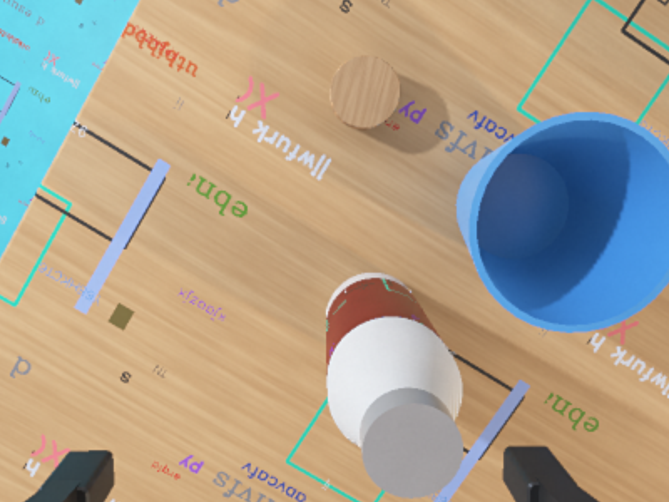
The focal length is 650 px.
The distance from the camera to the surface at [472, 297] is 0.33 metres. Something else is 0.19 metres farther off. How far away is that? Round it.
0.52 metres

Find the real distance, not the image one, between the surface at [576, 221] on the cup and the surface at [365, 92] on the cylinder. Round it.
0.12 metres

